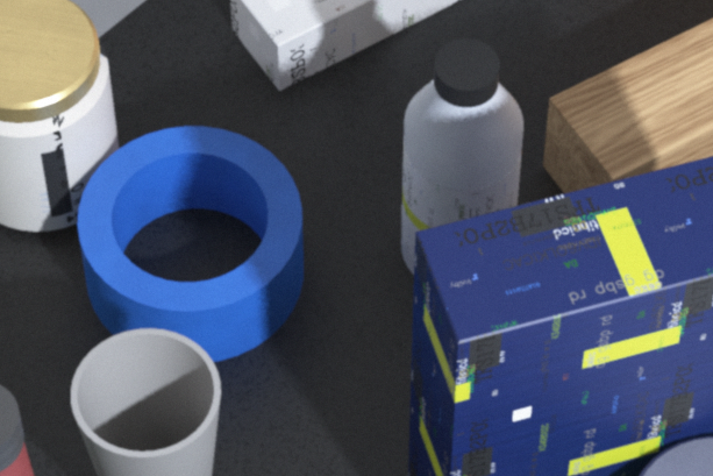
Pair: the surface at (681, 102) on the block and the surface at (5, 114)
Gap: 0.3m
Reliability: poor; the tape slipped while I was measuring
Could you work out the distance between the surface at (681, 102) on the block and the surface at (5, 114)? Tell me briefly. Estimated: 0.332m.
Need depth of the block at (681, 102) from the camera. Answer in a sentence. I'd estimate 1.354m.
